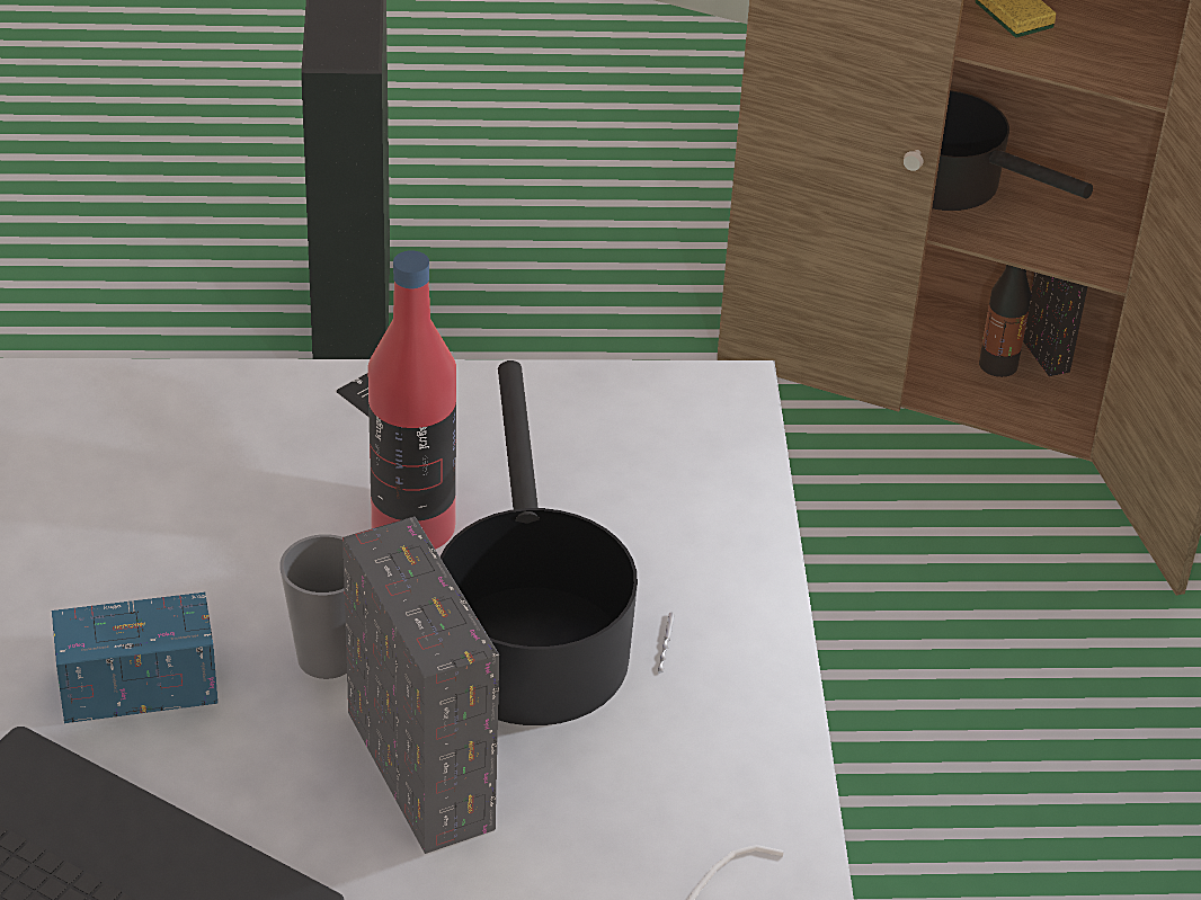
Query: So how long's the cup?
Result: 0.4 feet or so.
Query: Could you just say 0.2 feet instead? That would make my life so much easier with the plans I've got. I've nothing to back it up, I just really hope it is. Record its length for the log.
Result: Somewhere around 0.4 feet.
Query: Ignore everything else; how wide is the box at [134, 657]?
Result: About 0.4 feet.
